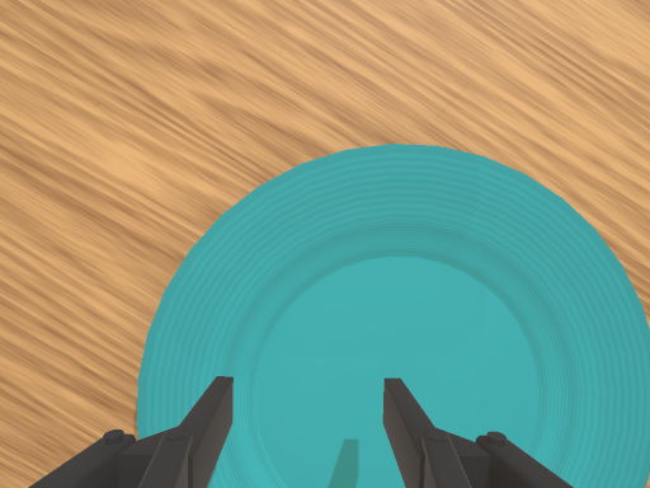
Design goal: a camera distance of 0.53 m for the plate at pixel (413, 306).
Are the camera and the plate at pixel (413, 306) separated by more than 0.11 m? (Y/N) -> Y.
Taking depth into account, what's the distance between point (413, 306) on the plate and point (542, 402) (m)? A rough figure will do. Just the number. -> 0.07
